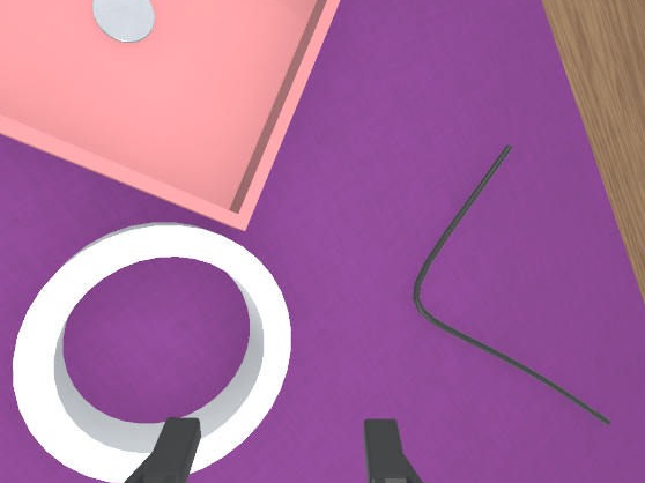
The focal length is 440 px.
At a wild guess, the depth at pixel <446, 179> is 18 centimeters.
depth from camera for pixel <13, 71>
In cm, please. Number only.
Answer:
15.9
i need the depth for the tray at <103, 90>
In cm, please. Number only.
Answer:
17.1
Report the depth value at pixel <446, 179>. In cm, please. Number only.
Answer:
24.6
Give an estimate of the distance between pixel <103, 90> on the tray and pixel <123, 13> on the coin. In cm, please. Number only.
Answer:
3.1
